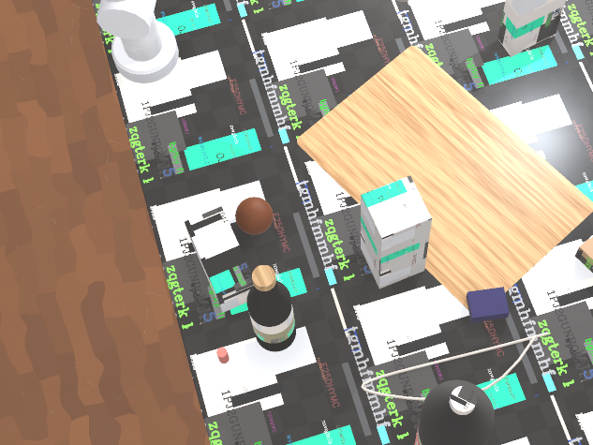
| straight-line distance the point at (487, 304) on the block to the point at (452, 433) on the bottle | 0.35 meters |
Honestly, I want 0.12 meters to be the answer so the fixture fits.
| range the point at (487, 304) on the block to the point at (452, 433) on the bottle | 0.35 meters |
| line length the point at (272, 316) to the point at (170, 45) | 0.54 meters |
